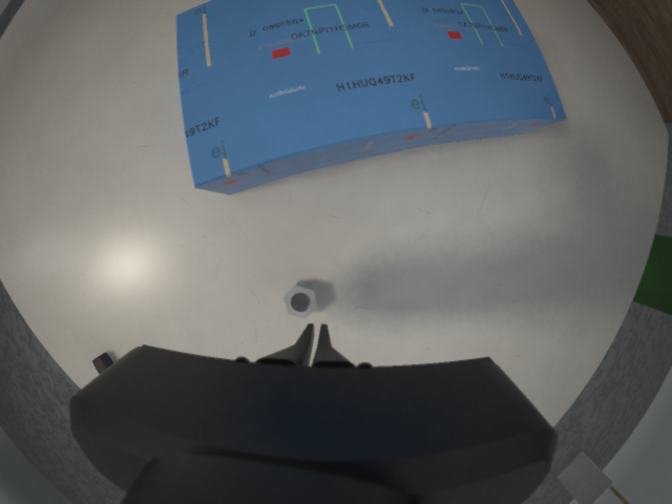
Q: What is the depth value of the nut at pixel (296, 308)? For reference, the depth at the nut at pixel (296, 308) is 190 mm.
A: 190 mm
